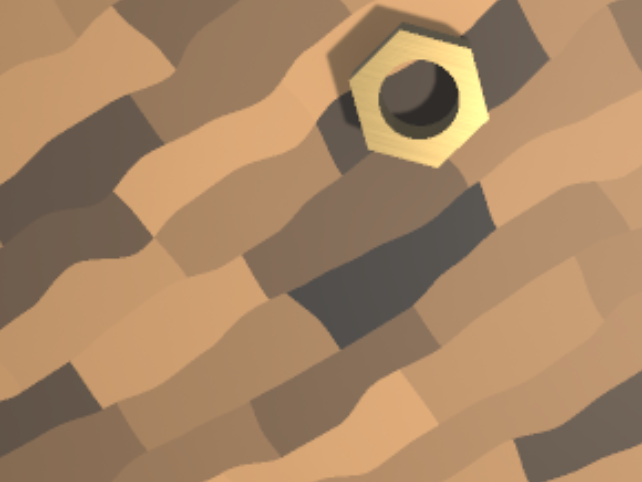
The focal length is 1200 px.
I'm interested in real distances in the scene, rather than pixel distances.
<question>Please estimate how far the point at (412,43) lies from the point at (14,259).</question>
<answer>6.1 in</answer>
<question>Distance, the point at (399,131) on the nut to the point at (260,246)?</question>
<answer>2.6 in</answer>
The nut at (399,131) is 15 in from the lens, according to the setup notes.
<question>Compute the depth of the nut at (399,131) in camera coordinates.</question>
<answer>15 in</answer>
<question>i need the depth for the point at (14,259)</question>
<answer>16.7 in</answer>
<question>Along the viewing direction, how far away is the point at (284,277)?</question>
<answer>16.4 in</answer>
